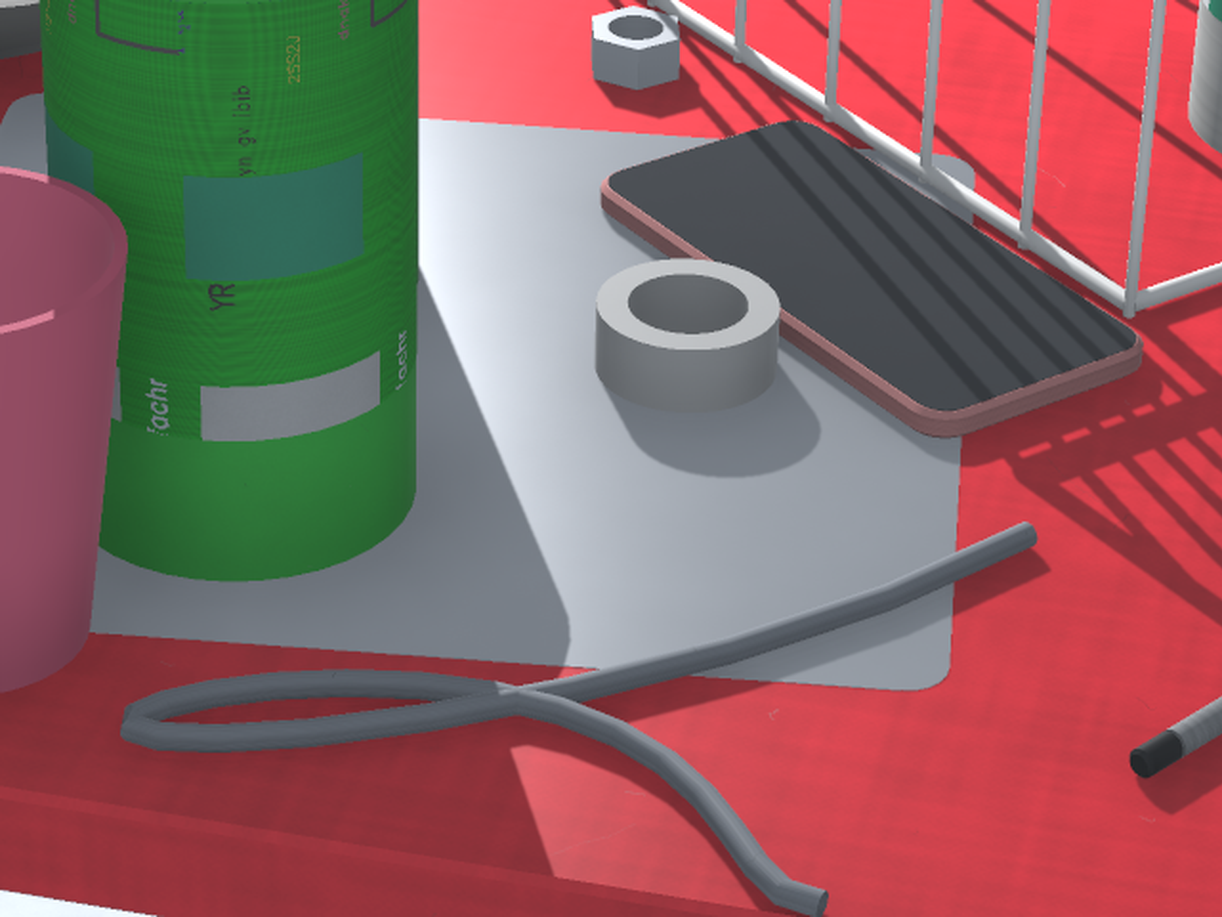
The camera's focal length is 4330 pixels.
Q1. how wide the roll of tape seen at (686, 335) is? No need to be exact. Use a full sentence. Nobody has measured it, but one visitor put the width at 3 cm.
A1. Measured across, the roll of tape seen at (686, 335) comes to 5 cm.

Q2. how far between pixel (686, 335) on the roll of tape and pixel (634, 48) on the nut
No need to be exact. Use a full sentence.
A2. In the real scene, pixel (686, 335) on the roll of tape and pixel (634, 48) on the nut are separated by 18 cm, point to point.

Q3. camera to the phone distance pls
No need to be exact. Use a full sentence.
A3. The camera sees the phone at a depth of 118 cm.

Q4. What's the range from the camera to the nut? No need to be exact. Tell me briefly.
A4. Measured from the camera, the nut is 128 cm away.

